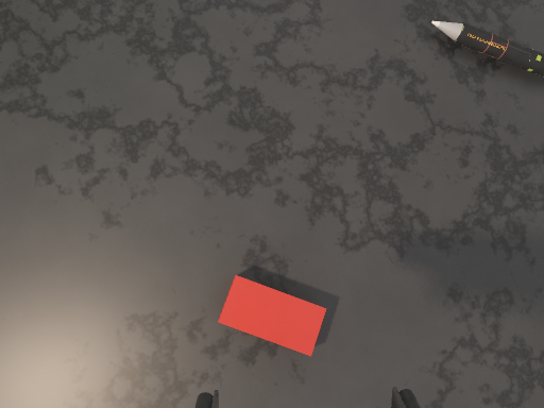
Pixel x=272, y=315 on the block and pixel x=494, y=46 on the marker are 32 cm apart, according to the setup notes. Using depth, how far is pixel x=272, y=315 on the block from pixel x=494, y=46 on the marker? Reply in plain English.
Based on your figure, 32 cm.
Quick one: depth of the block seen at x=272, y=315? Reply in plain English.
Depth: 34.4 cm.
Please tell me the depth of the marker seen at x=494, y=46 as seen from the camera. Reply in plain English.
42.3 cm.
